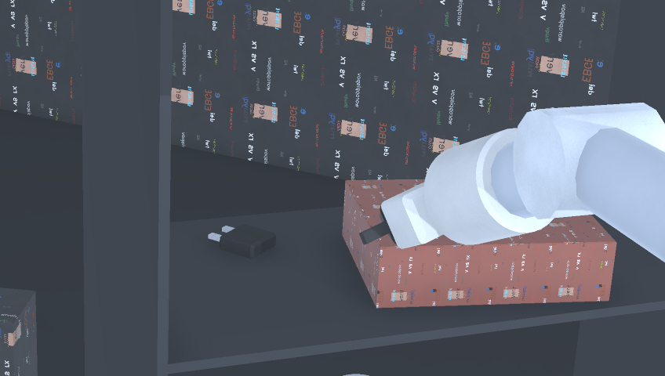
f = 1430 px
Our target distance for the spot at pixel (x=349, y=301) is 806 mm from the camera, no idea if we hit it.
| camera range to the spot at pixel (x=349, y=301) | 1240 mm |
